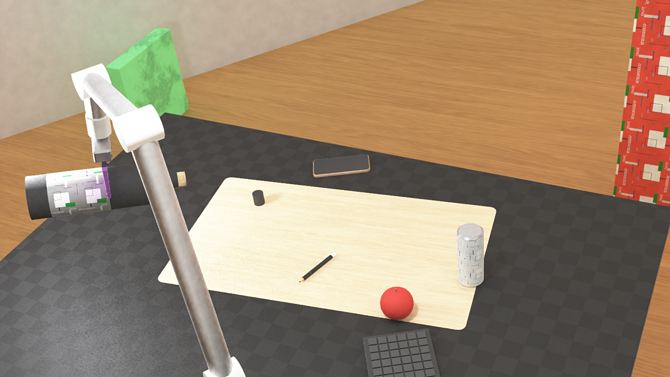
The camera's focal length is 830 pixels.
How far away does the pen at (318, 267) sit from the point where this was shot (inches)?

It's 70.9 in away.

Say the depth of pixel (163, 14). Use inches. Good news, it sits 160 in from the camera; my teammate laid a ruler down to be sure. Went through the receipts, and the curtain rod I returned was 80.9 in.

No need to estimate: it's 160 in.

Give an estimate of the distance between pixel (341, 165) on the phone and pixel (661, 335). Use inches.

Straight line: 48.7 in.

